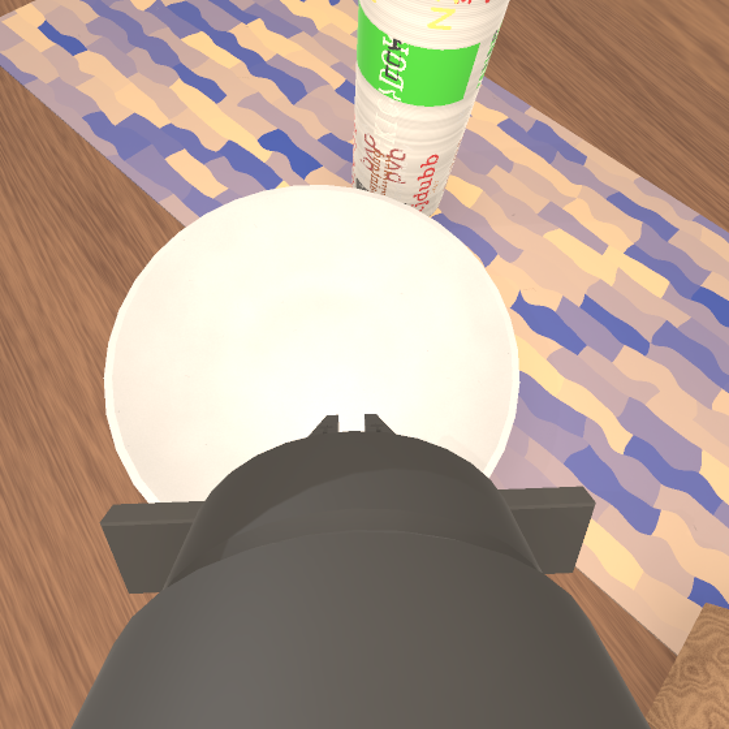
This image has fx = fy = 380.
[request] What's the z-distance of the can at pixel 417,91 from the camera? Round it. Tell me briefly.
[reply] The range from the camera to the can at pixel 417,91 is 14 centimeters.
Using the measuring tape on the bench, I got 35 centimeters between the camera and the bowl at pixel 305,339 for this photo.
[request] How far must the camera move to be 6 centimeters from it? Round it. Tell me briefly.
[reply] That would be 29 centimeters.
